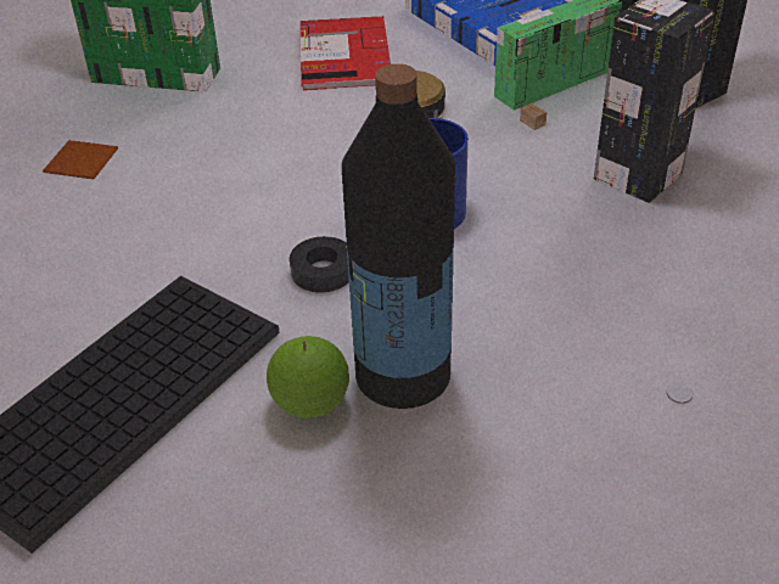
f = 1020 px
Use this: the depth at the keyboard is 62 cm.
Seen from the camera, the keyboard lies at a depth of 62 cm.
